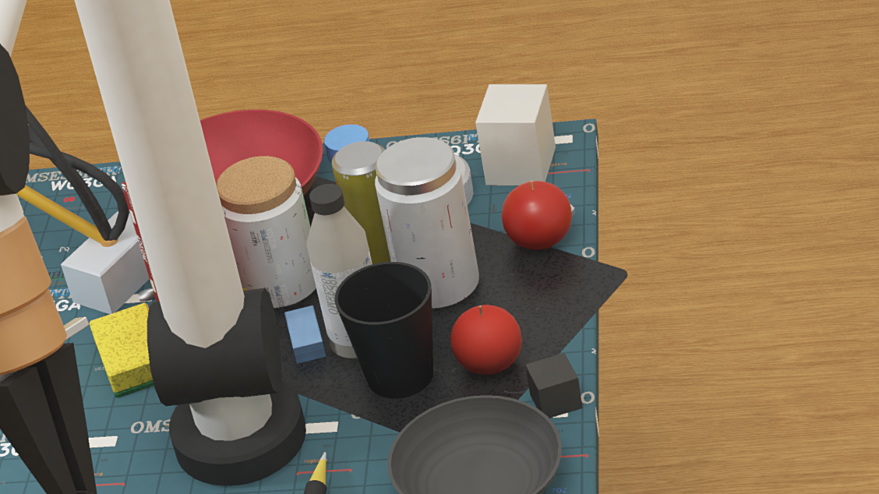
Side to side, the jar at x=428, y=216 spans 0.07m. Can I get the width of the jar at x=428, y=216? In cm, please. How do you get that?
Real size = 7.0 cm, as given
There's nothing to calculate: the width is 7.0 cm.
